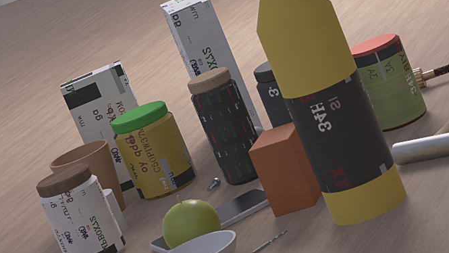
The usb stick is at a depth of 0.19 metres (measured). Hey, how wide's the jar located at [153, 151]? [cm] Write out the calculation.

Depth ≈ 225.0 cm
Endpoints: (124, 163), (182, 138)
Size in pixels = sqrt((182 - 124)^2 + (163 - 138)^2) = 63 px
Focal length ≈ 1640 px
True size = depth * size in pixels / focal length = 225.0 * 63 / 1640 = 8.6 cm
